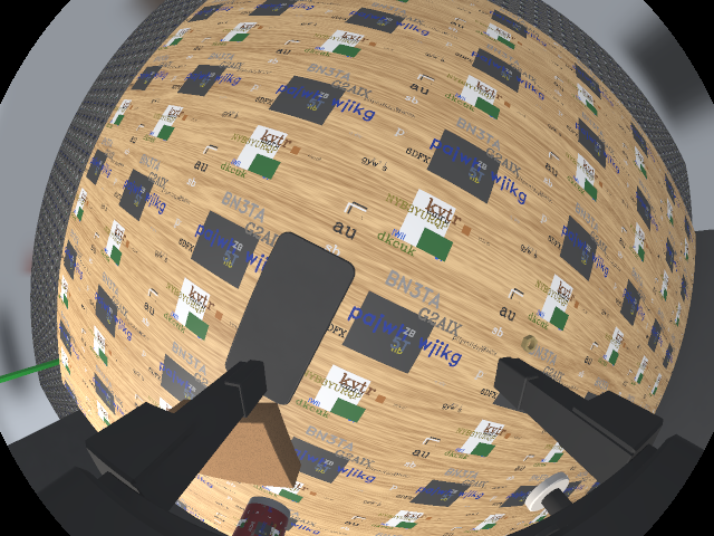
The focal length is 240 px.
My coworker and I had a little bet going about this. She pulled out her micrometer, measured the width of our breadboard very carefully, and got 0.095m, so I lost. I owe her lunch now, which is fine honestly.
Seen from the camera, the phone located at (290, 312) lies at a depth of 0.208m.
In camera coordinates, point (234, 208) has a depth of 0.217m.
